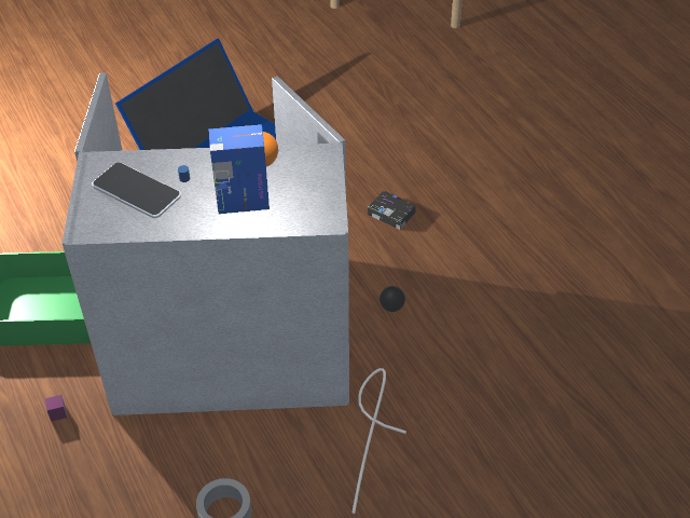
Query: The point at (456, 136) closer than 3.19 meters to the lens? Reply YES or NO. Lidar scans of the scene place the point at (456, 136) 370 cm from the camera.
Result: NO
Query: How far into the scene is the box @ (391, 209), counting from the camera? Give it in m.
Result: 3.41 meters
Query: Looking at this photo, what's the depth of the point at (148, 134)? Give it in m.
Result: 3.51 meters
